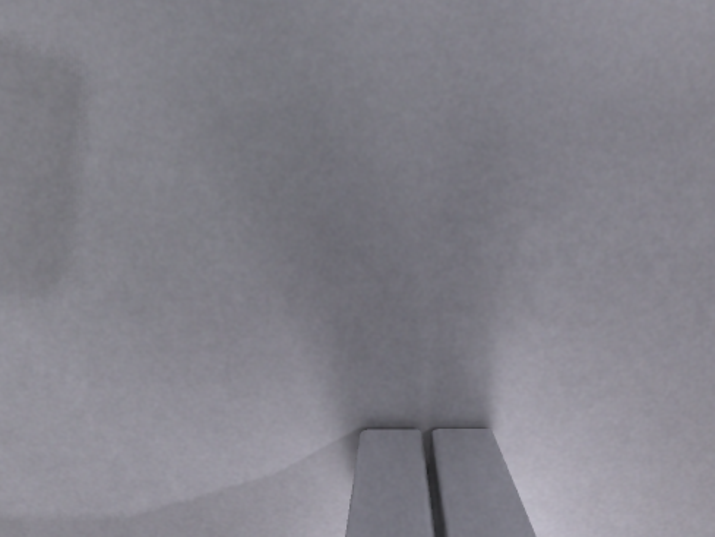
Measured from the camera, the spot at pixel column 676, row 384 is 90 millimeters away.
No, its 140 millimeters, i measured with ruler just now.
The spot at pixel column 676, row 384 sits 140 millimeters from the camera.
